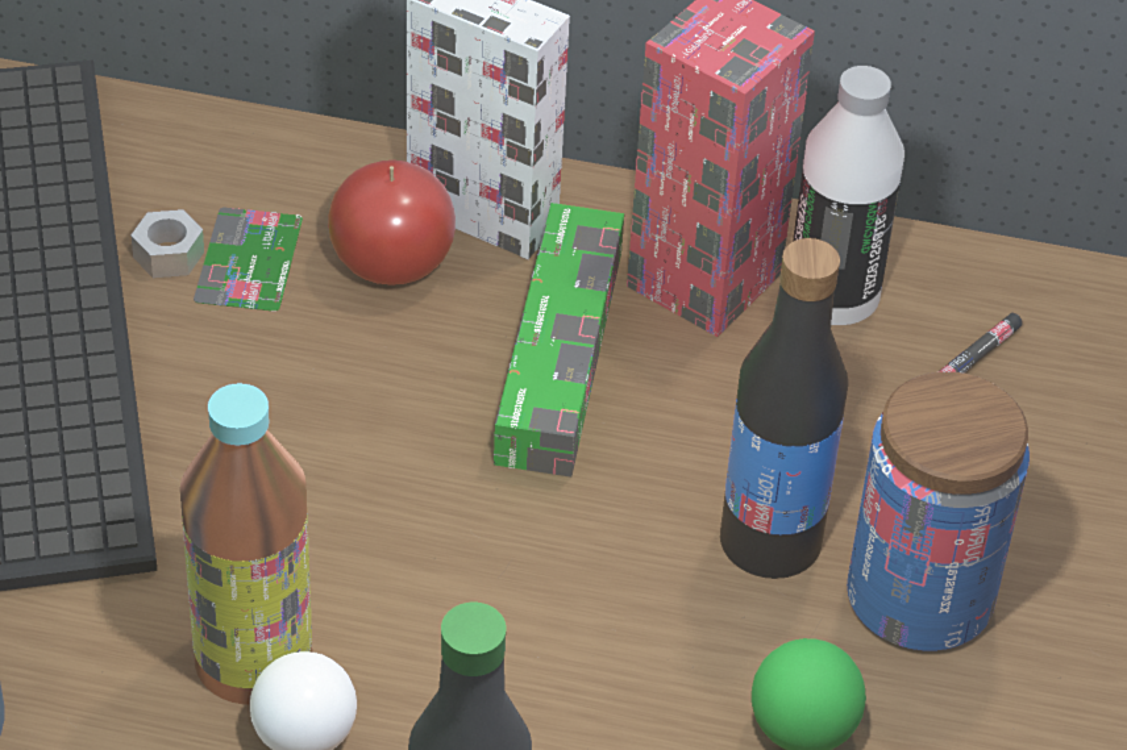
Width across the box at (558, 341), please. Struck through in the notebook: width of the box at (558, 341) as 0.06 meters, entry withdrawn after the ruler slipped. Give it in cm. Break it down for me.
Depth ≈ 170.7 cm
Edges: (519, 330), (600, 348)
Size in pixels = √((600 − 519)² + (348 − 330)²) = 83 px
Focal length ≈ 2840 px
Physical size = depth × size in pixels ÷ focal length = 170.7 × 83 ÷ 2840 = 5.0 cm
